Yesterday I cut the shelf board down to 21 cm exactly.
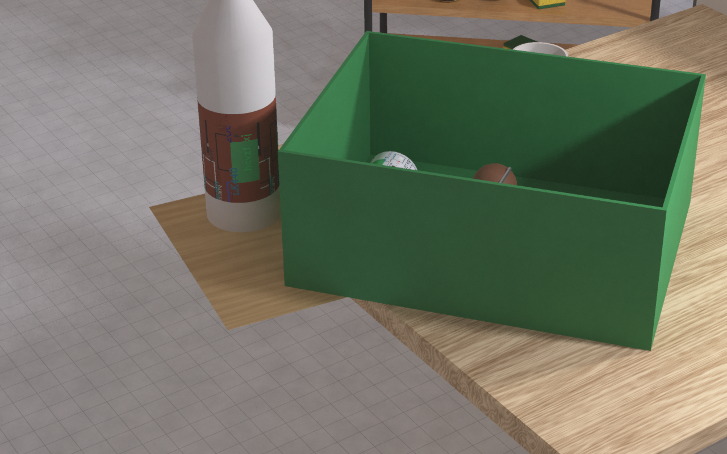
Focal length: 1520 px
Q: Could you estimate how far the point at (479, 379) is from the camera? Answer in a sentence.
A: The point at (479, 379) has a depth from the camera of 152 cm.
